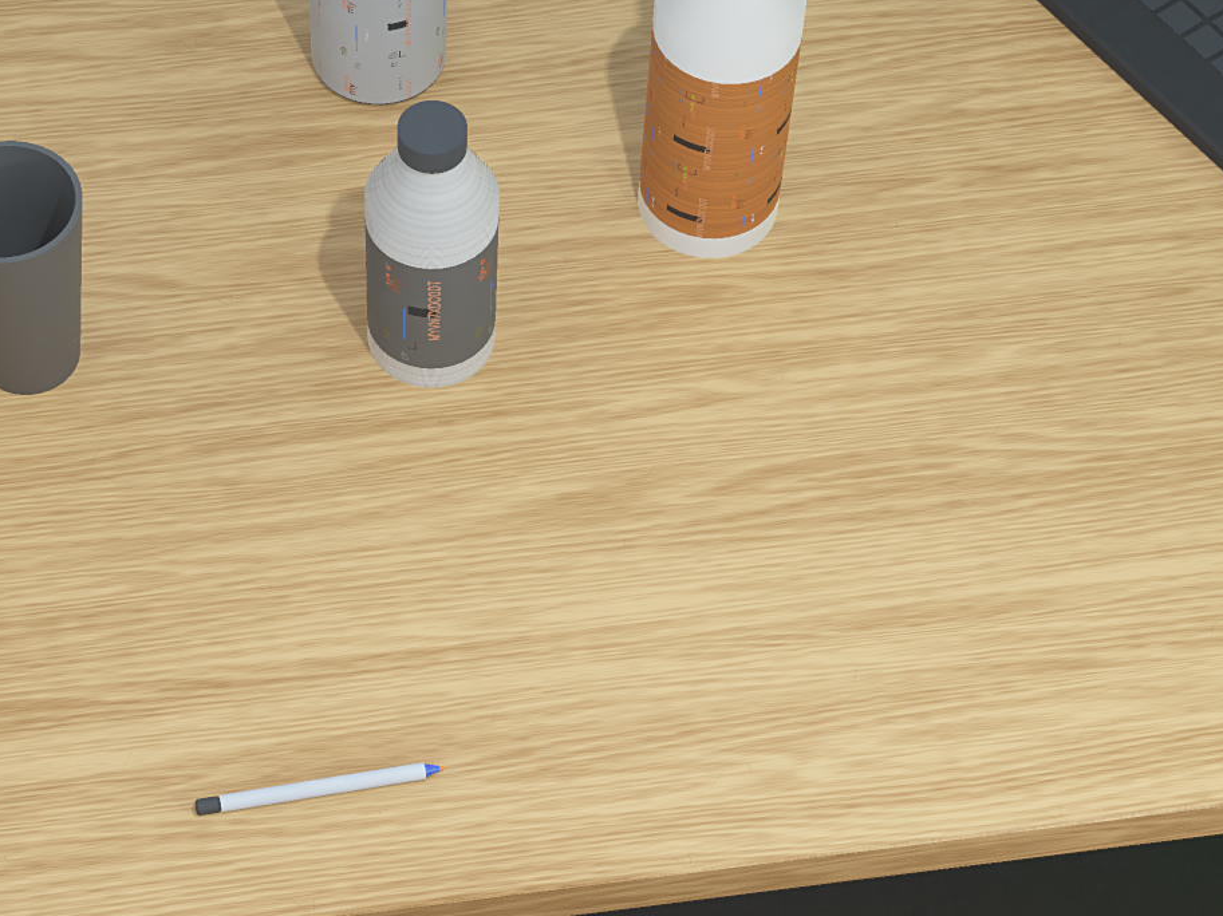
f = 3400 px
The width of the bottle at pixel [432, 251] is 0.06 m.
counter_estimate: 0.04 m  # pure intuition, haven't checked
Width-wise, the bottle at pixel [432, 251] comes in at 0.06 m.
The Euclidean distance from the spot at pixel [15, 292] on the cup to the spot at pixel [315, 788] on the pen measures 0.25 m.
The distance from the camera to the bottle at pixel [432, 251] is 1.47 m.
